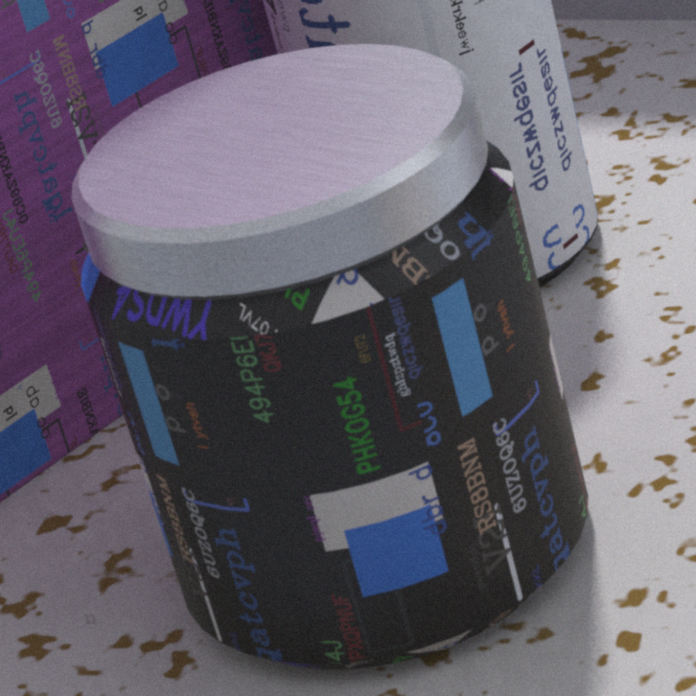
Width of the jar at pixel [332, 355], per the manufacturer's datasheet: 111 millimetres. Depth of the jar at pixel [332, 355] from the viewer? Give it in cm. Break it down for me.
Actual span = 11.1 cm (given)
Endpoints: (127, 427), (540, 291)
Span in pixels = √((540 − 127)² + (427 − 291)²) = 435 px
Focal length ≈ 2610 px
Distance from the camera = focal length × actual span ÷ span in pixels = 2610 × 11.1 ÷ 435 = 66.6 cm
